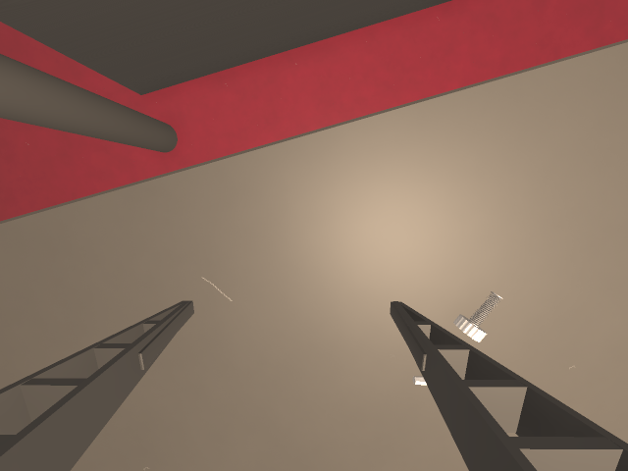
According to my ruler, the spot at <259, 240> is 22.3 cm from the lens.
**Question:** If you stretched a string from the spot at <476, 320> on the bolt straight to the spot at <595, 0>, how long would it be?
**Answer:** 152.7 cm

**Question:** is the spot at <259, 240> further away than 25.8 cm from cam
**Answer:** no

